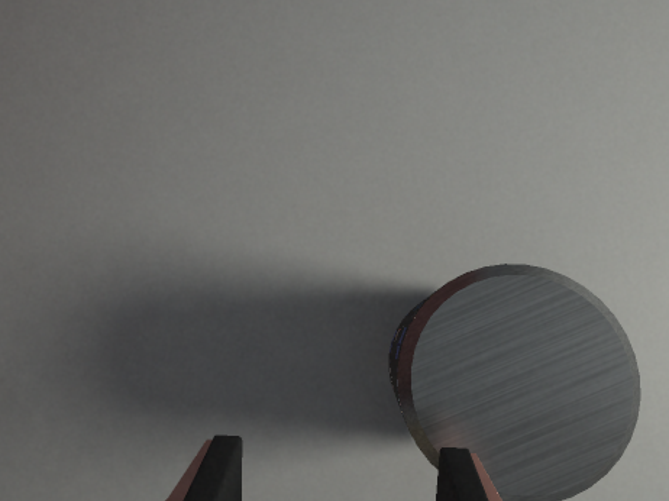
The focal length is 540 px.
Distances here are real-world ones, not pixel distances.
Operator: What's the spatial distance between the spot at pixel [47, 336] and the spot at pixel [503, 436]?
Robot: 24.4 cm
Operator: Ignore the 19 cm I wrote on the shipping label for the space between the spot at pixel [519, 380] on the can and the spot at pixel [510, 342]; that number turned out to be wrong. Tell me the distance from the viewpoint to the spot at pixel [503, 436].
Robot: 16.4 cm
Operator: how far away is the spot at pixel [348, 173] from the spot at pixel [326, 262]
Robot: 5 cm
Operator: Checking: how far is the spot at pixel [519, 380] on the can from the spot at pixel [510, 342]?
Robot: 1.2 cm
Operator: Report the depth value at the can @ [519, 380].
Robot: 16.7 cm
